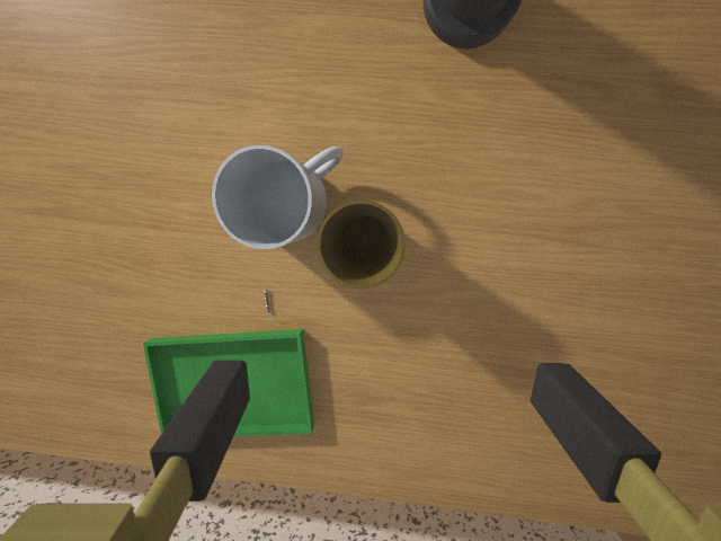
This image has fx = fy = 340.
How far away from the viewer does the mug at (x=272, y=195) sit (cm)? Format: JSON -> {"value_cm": 36.4}
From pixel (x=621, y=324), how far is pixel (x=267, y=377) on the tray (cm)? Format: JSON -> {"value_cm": 40.3}
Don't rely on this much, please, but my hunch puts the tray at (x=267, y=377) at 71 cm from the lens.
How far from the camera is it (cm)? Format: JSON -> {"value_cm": 40.2}
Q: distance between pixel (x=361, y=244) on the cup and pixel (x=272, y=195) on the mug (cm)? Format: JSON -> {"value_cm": 11}
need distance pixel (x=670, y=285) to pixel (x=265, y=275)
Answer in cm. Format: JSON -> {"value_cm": 43.8}
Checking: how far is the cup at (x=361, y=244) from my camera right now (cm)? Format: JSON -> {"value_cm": 36.6}
